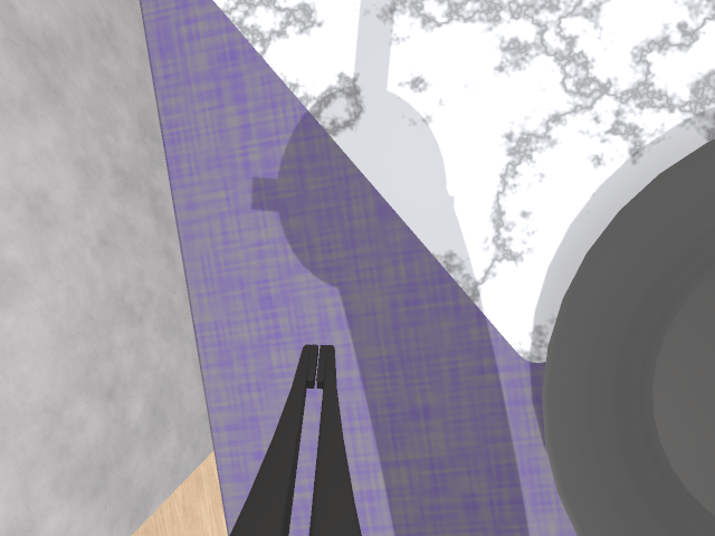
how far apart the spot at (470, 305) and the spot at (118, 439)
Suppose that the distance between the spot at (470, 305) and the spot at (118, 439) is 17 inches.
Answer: 17 inches.
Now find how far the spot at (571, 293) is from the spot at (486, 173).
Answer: ~2.2 inches.
